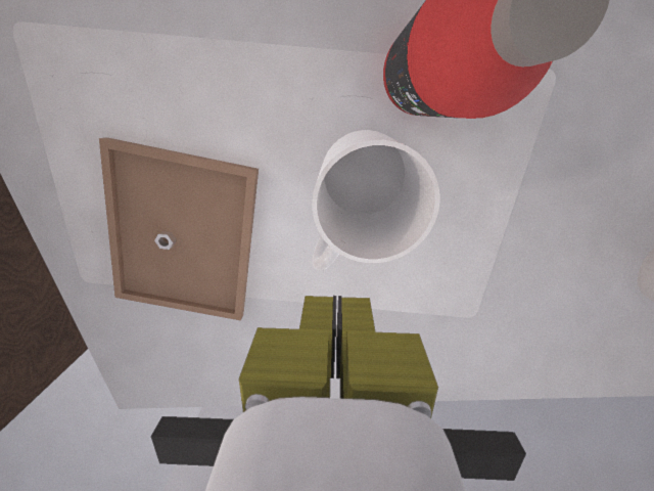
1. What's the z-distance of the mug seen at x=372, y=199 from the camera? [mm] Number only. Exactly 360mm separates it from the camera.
360
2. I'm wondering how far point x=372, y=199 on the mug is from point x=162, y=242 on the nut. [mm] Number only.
268
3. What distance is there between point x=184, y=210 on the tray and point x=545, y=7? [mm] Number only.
368
